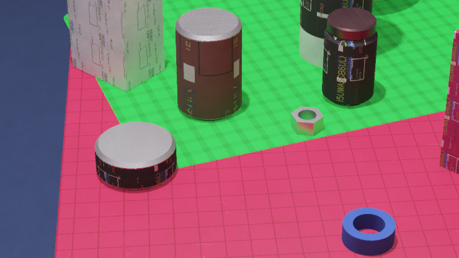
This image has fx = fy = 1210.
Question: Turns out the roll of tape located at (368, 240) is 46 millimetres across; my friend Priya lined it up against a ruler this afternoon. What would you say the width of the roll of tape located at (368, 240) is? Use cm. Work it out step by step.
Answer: Actual size ≈ 4.6 cm (as stated)
No estimate is needed, so the answer is 4.6 cm.
